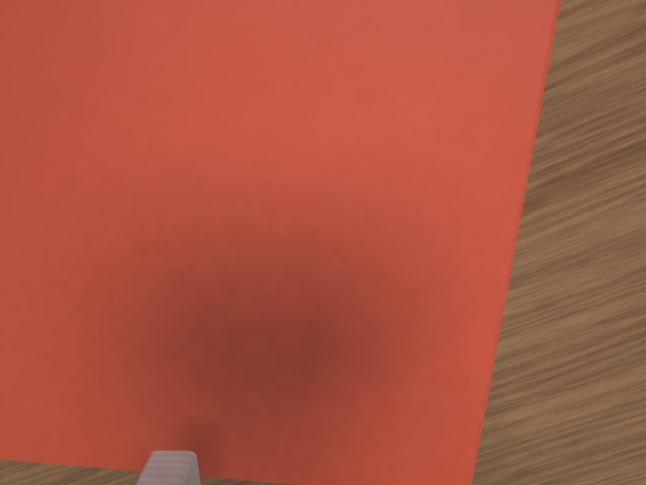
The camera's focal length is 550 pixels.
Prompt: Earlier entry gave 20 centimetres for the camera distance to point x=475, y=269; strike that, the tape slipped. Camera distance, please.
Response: 9 centimetres

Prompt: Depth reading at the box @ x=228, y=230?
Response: 9.2 centimetres

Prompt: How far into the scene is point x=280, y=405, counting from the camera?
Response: 10.4 centimetres

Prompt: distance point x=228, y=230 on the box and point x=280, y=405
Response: 3.6 centimetres

